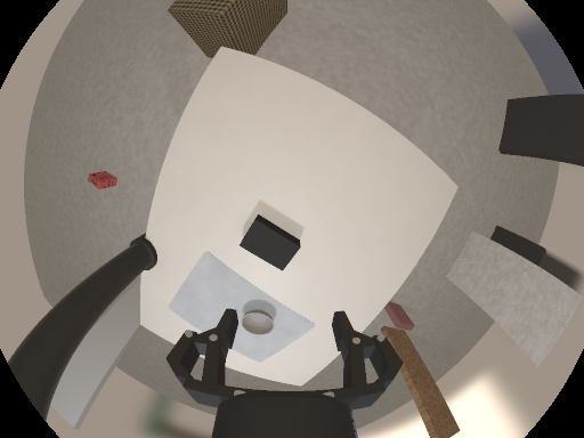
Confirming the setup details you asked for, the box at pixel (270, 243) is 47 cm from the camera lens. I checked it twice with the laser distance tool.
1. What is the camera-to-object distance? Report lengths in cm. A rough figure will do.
47 cm
